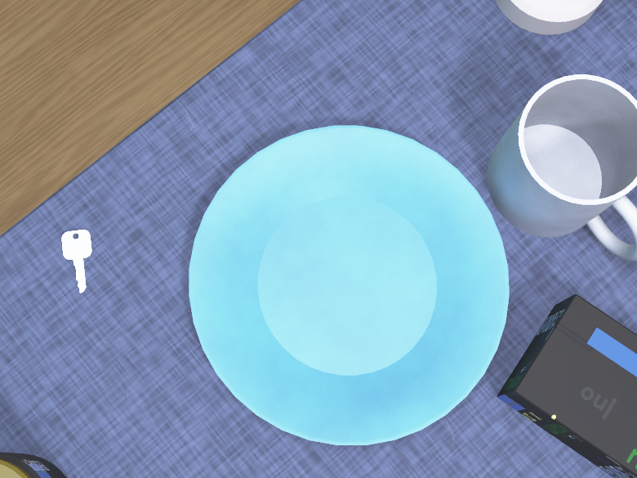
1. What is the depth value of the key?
That's 34.4 in.
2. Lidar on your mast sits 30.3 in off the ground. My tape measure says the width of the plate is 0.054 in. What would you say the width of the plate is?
It looks closer to 8 in, so I'd double-check that 0.054 in.
